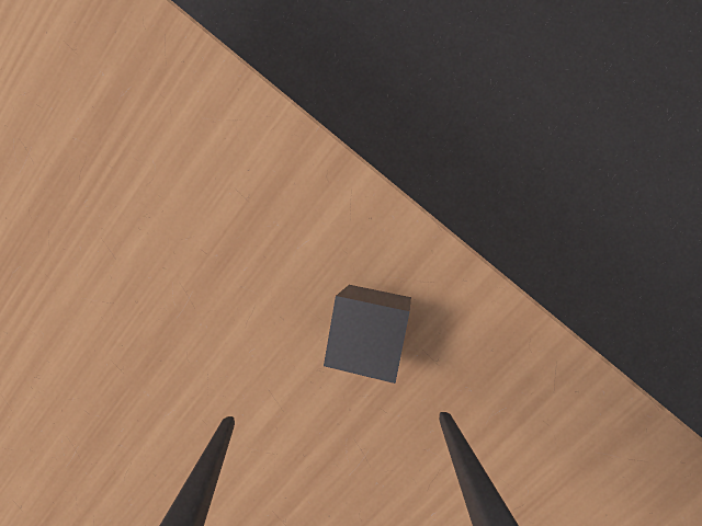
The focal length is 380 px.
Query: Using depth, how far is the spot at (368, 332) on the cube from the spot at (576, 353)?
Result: ~12.6 centimetres
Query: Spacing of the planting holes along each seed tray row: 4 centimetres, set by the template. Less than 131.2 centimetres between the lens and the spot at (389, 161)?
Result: Yes
